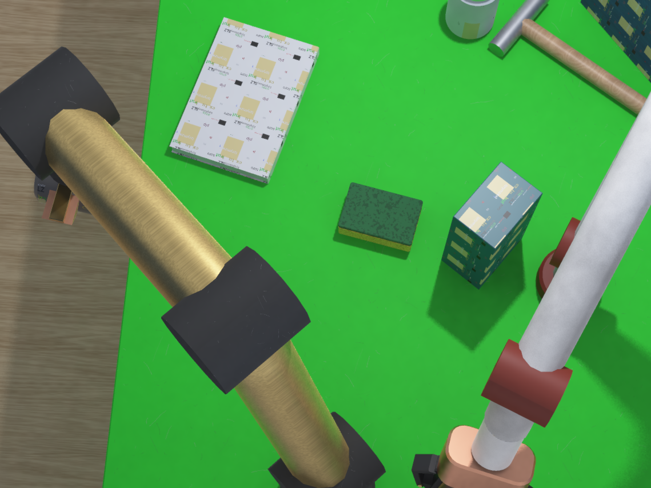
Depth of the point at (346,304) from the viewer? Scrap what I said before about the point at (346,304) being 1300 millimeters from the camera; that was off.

1622 millimeters

